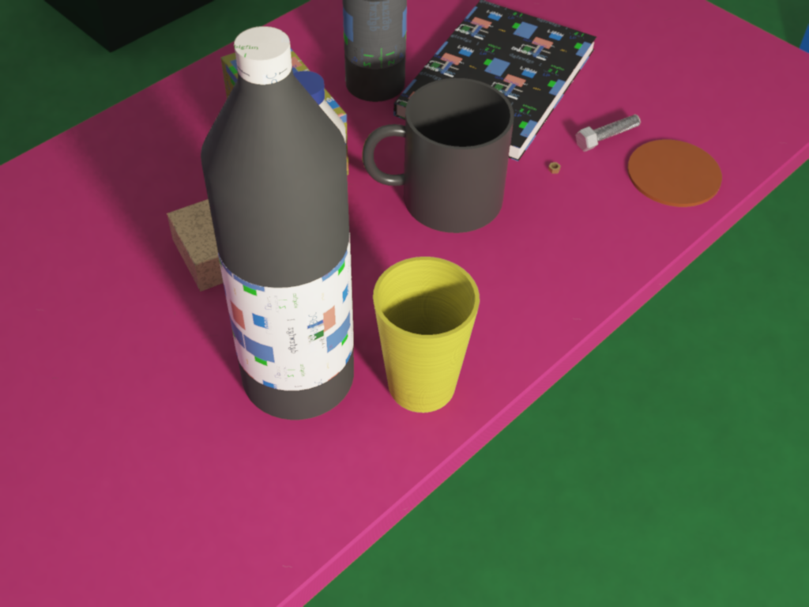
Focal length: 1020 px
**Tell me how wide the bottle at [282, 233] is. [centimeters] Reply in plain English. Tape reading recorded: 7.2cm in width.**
Width-wise, the bottle at [282, 233] comes in at 7.2 cm.

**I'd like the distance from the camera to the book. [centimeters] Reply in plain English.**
The camera is separated from the book by 87 cm.

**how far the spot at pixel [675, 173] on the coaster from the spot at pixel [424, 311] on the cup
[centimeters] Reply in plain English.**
The distance from the spot at pixel [675, 173] on the coaster to the spot at pixel [424, 311] on the cup is 27.2 cm.

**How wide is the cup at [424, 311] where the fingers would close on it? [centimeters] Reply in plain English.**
Width-wise, the cup at [424, 311] comes in at 5.7 cm.

